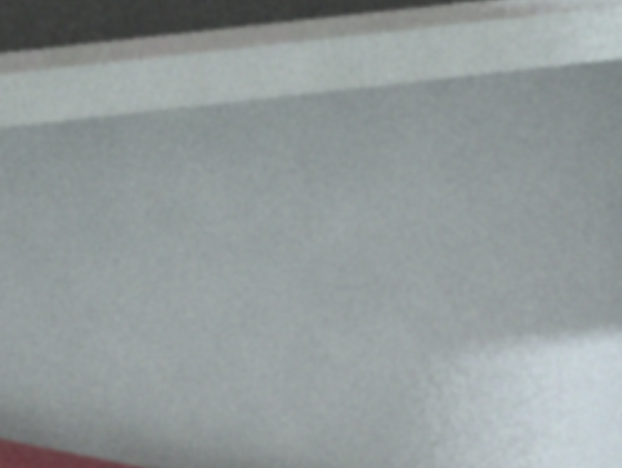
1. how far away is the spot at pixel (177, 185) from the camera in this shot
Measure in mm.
108
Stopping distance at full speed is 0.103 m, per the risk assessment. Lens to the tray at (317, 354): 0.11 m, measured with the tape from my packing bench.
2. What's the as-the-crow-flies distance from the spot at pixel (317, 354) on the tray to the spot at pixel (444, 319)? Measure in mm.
15
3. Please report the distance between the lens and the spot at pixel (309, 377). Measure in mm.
111
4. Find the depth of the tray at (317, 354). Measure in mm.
110
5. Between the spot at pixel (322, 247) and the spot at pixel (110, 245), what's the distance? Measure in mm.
23
